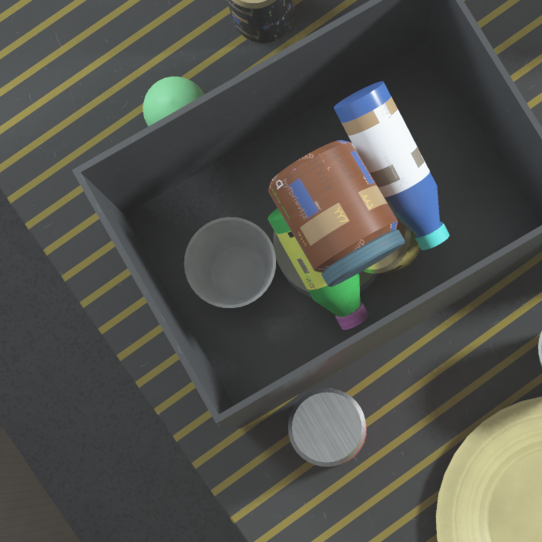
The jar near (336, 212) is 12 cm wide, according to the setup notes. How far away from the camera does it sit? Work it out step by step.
Real span = 12.0 cm (as stated)
Endpoints: (294, 236), (377, 187)
Span in the image = √((377 − 294)² + (236 − 187)²) = 96 px
Focal length ≈ 1370 px
Distance = focal length × real span / span in the image = 1370 × 12.0 / 96 = 171.2 cm
